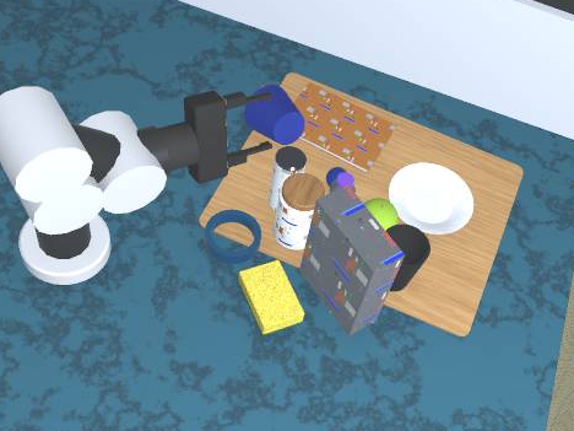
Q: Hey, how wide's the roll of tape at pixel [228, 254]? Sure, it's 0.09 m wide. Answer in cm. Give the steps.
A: Physical size ≈ 9.0 cm, as given
There's nothing to calculate: the width is 9.0 cm.
